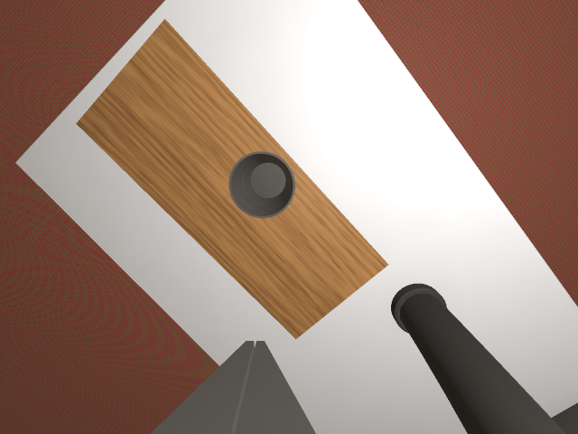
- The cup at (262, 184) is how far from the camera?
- 46.9 cm
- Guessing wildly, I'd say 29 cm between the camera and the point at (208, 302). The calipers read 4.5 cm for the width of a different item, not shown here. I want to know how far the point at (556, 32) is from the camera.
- 97.5 cm
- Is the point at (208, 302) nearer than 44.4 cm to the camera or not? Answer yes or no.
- no
